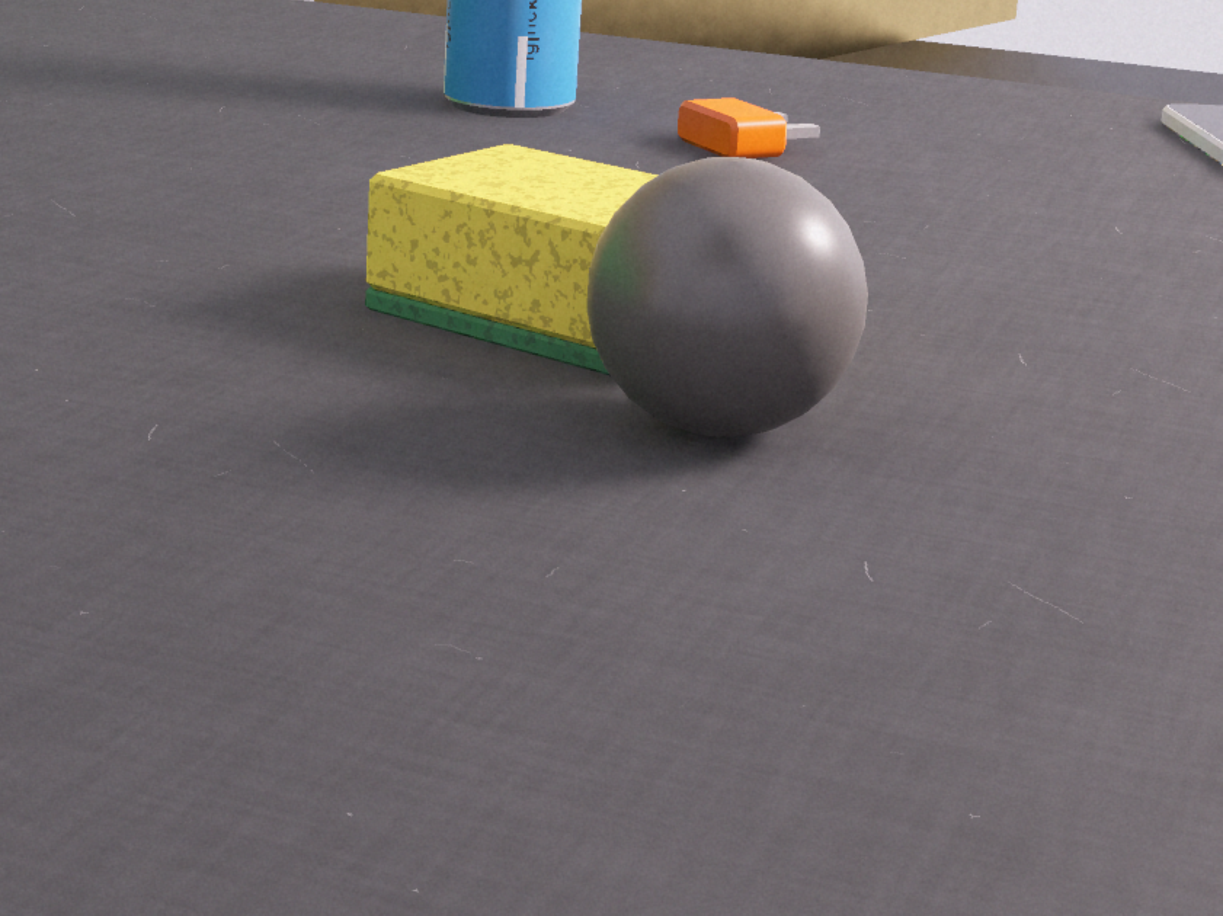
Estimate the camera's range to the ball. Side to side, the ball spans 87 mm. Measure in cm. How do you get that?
Actual size: about 8.7 cm (as stated)
Endpoints: (627, 396), (826, 198)
Size in the image = sqrt((826 - 627)^2 + (396 - 198)^2) = 281 px
Focal length: about 2360 px
Depth = focal length * actual size / size in the image = 2360 * 8.7 / 281 = 73.1 cm
